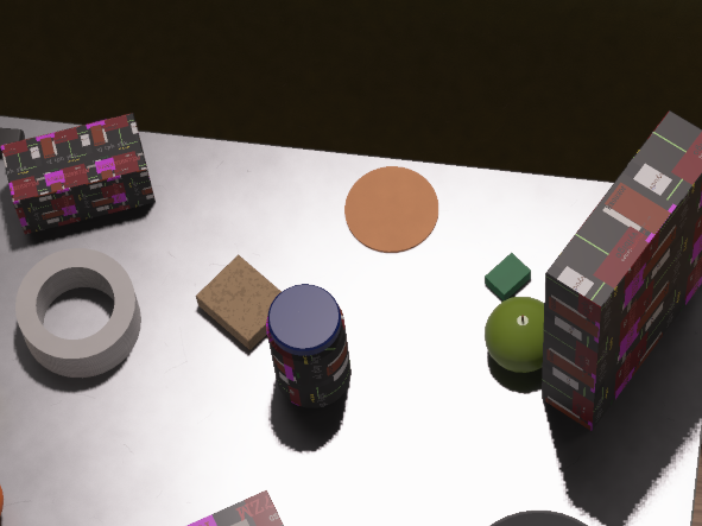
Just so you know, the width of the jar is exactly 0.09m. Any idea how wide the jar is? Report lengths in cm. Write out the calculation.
Actual size = 9.0 cm (given)
No estimate is needed, so the answer is 9.0 cm.
